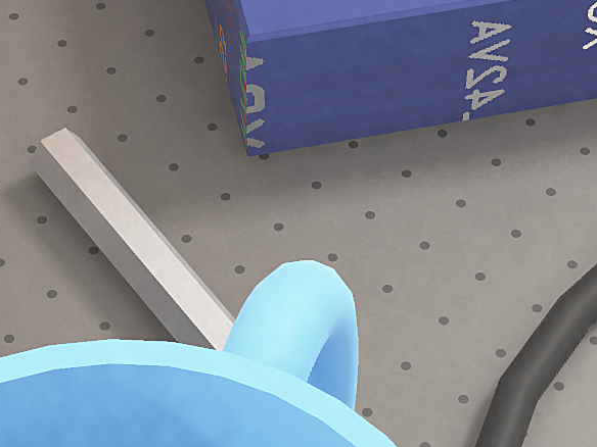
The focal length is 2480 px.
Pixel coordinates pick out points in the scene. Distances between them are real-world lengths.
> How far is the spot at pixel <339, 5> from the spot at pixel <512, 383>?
Roughly 64 millimetres in a straight line.
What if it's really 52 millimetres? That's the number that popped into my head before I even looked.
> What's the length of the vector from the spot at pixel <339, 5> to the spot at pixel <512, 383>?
They're about 64 millimetres apart.
